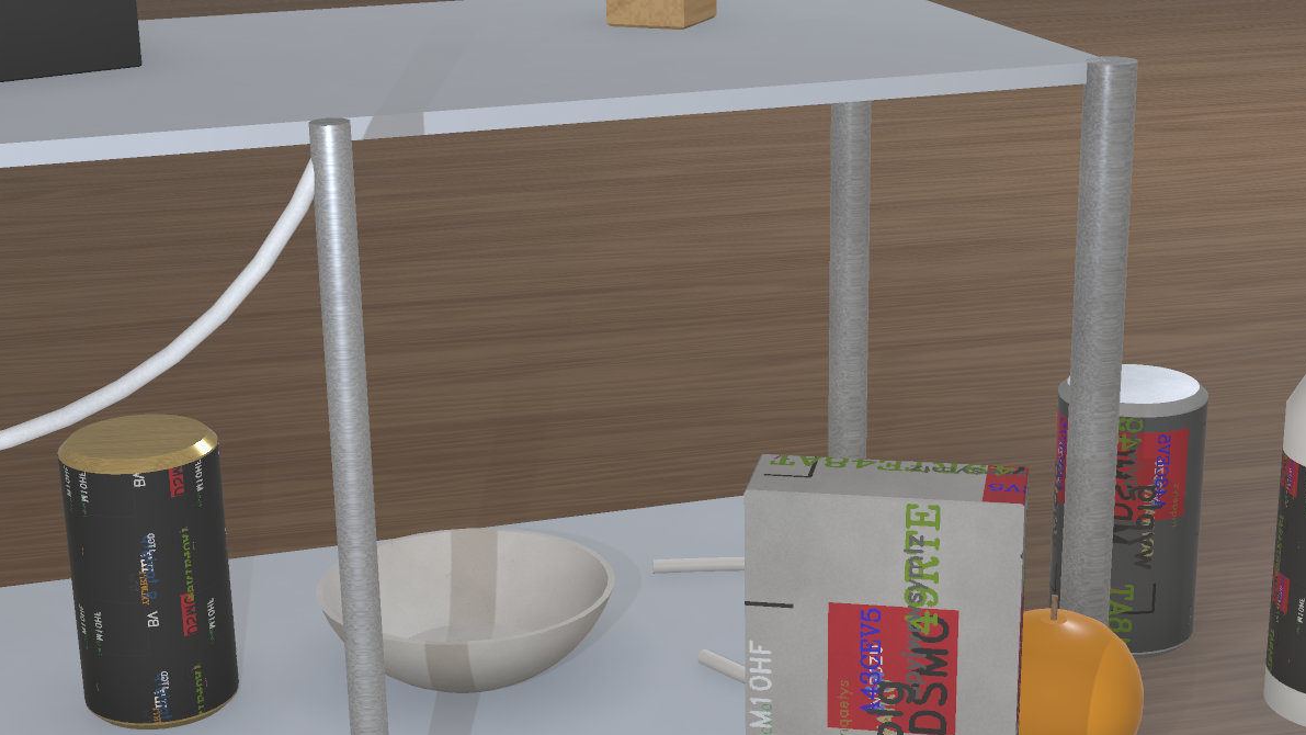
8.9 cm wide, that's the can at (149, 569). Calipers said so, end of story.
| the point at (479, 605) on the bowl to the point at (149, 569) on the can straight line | 24.3 cm |
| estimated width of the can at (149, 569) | 8.9 cm |
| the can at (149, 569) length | 18.3 cm |
